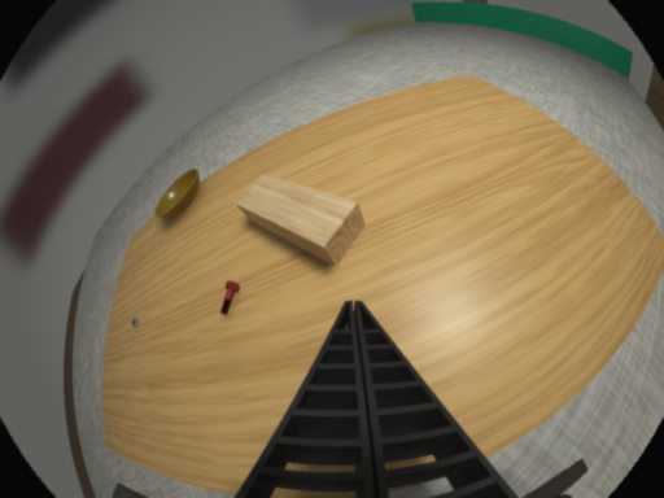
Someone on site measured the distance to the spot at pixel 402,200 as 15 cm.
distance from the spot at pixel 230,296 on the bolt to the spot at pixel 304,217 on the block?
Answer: about 7.5 cm
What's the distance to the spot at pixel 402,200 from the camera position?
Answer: 15 cm
